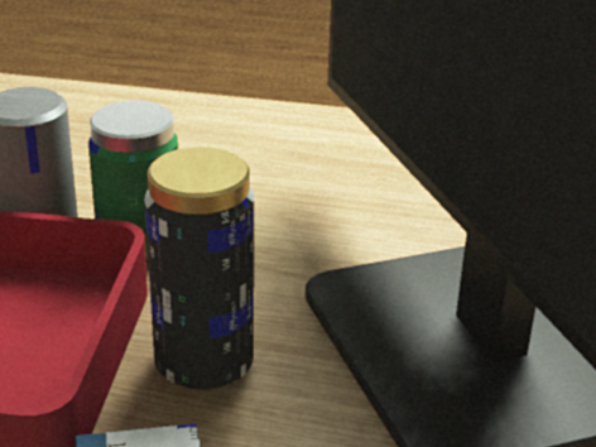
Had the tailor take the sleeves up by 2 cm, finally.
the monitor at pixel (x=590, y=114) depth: 54.7 cm.
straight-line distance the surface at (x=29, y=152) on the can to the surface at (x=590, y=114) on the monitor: 41 cm.
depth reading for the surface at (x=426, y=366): 70.5 cm.
